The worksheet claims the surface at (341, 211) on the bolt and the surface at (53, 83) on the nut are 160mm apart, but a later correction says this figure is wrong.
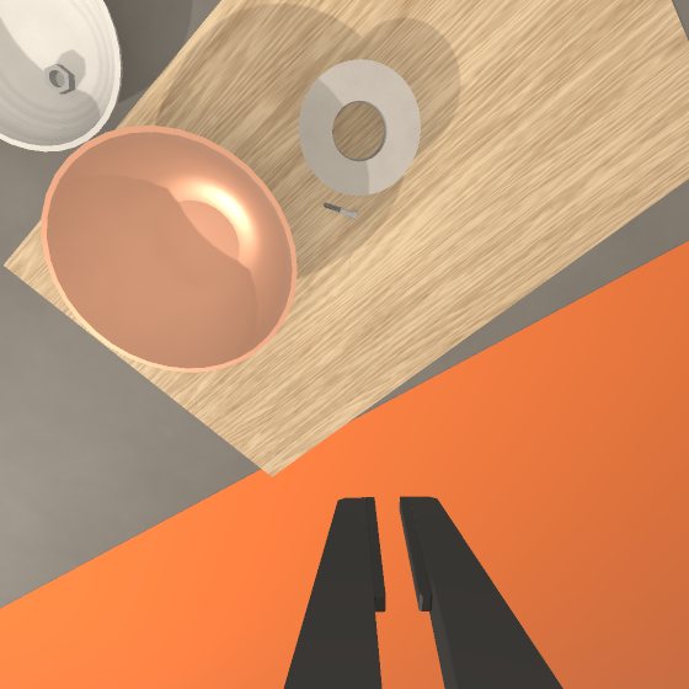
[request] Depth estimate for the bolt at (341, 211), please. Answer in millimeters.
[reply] 287mm.
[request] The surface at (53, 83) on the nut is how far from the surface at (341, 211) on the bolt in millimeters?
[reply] 180mm.
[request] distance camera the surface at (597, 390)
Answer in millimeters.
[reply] 1204mm.
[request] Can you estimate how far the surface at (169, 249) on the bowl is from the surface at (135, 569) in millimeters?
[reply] 1597mm.
